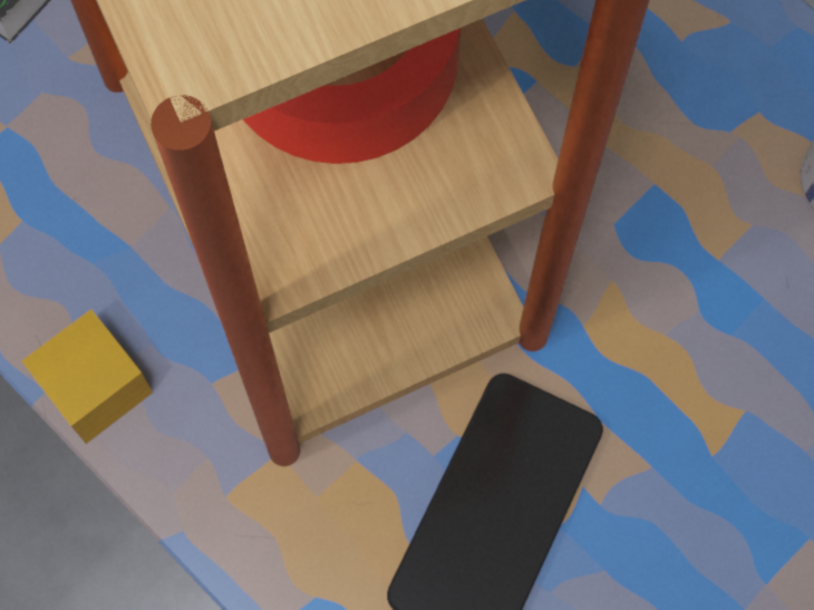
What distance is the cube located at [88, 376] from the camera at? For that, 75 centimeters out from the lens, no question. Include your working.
Distance from the camera ≈ 75.0 cm (as stated)
No estimate is needed, so the answer is 75.0 cm.
